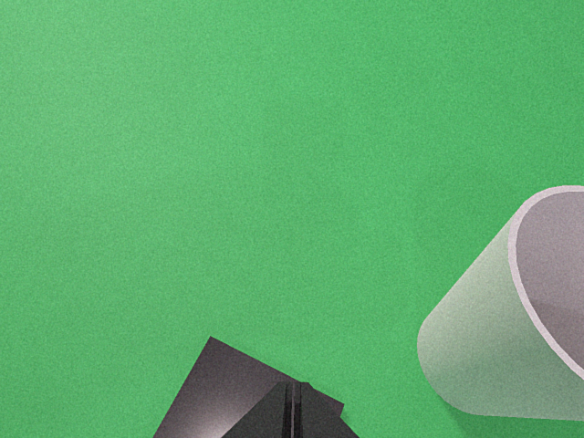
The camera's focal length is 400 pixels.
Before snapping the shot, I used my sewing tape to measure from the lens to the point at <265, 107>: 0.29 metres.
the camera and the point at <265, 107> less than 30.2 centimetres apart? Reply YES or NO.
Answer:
YES.
